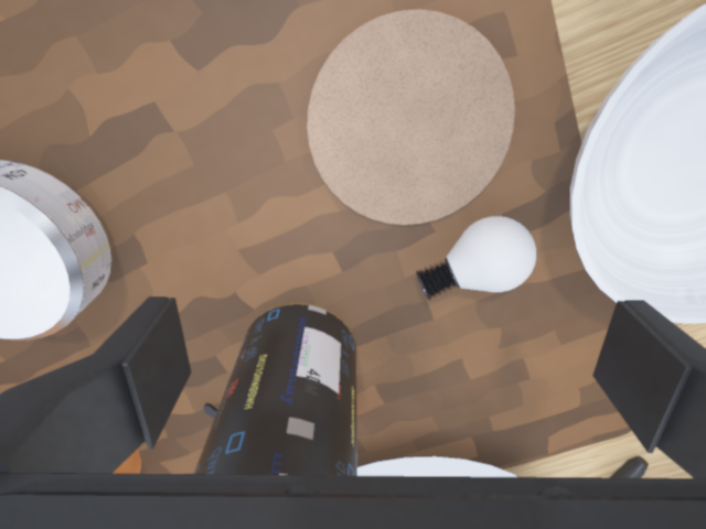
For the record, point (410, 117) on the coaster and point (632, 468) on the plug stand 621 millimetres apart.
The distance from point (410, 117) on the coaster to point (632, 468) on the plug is 621 millimetres.
